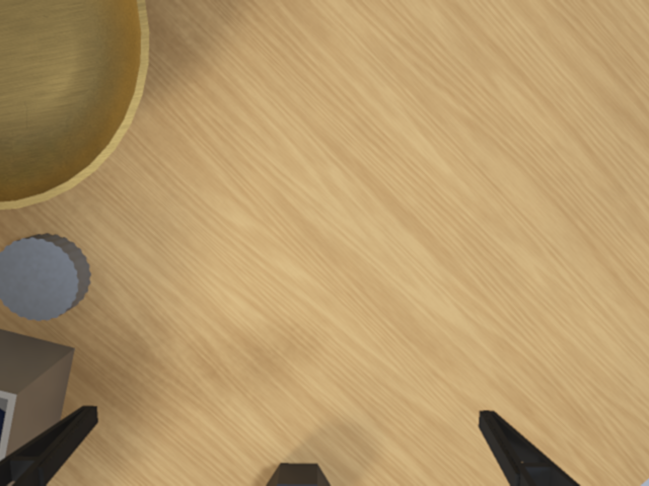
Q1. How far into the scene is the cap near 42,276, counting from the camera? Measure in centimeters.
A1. 22.8 cm

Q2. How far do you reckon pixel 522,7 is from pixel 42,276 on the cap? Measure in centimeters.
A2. 23.8 cm

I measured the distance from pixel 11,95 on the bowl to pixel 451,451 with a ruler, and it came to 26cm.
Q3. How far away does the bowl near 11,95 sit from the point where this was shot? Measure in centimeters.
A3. 22.3 cm

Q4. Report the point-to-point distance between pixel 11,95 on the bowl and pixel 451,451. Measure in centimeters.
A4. 26 cm

